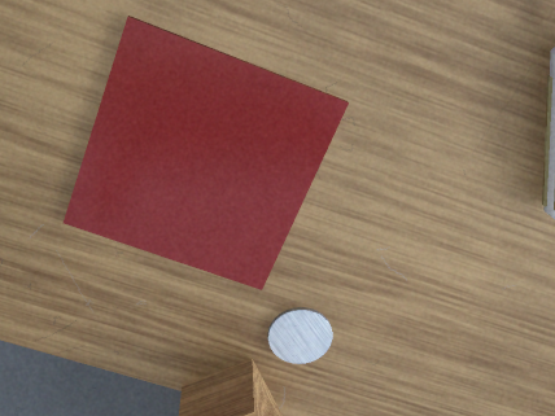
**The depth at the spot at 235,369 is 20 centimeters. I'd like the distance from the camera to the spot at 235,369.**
20 centimeters

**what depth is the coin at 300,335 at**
19.7 centimeters

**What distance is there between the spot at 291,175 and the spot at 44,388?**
10.6 centimeters

